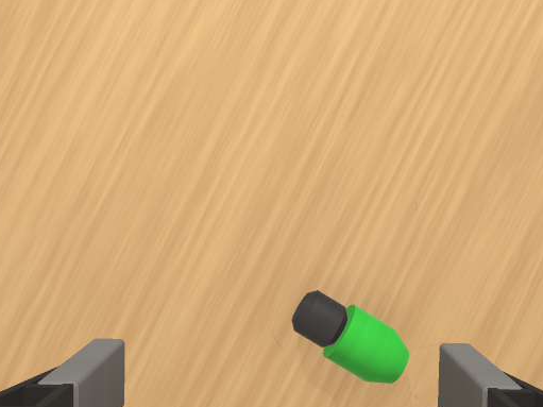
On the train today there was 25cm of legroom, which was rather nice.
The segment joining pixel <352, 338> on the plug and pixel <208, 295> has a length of 5cm.
